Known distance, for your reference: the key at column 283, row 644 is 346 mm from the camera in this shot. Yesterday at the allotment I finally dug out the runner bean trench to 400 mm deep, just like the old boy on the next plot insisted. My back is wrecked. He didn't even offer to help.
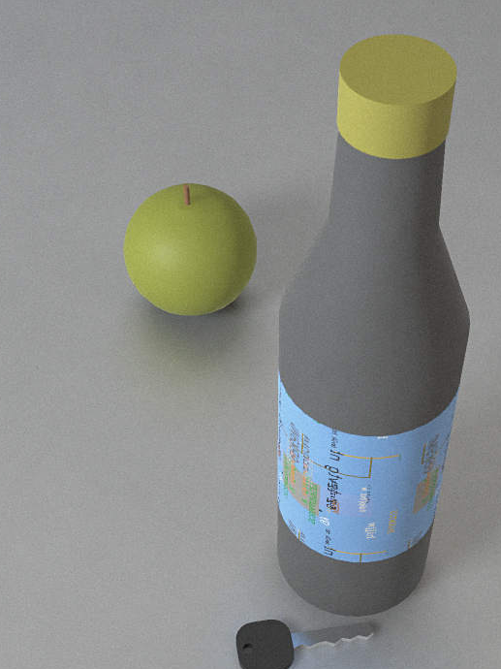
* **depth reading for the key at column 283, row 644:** 346 mm
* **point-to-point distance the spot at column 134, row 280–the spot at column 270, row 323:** 51 mm
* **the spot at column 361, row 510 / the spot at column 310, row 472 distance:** 17 mm
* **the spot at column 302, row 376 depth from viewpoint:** 286 mm
